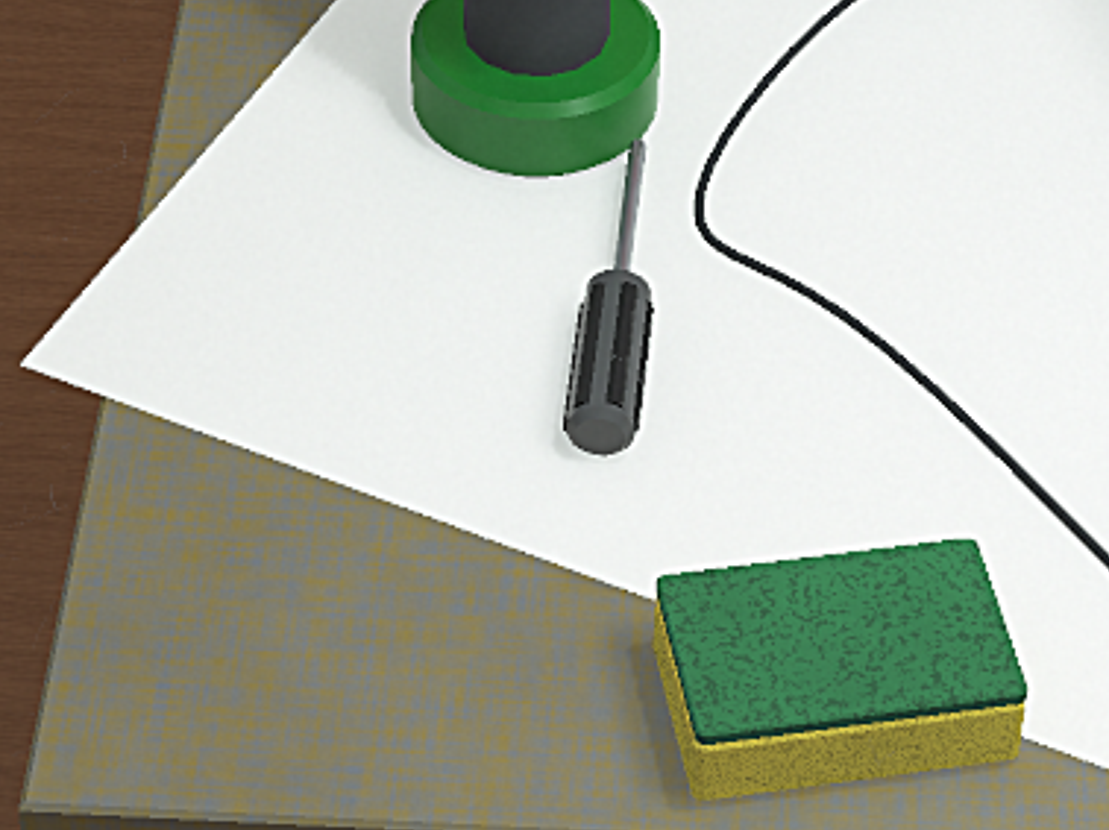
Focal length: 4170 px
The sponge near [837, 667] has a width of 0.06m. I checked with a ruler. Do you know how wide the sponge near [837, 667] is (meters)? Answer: 0.06
